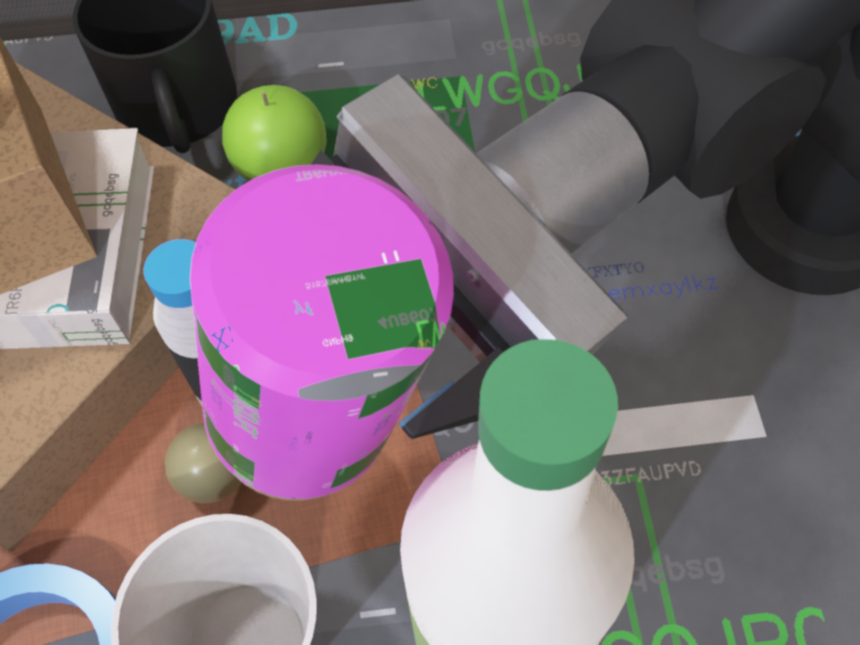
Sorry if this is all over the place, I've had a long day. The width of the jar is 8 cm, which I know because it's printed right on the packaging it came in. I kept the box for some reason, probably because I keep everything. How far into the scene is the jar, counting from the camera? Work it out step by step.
Physical size: about 8.0 cm (from the question)
Edge pixels: (196, 343), (448, 318)
Apparent size = sqrt((448 - 196)^2 + (343 - 318)^2) = 253 px
Focal length: about 930 px
Depth = focal length * physical size / apparent size = 930 * 8.0 / 253 = 29.4 cm
